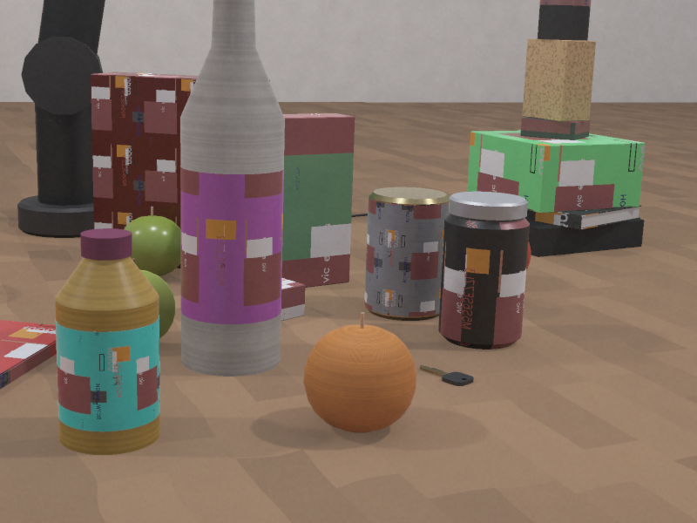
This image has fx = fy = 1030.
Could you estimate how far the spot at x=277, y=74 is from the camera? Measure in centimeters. Approximately 334.3 centimetres
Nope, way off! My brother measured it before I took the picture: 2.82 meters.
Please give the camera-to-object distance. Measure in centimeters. 282 centimetres
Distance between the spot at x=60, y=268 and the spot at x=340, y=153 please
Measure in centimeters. Approximately 26.6 centimetres
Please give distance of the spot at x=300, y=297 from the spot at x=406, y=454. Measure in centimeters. Approximately 25.8 centimetres
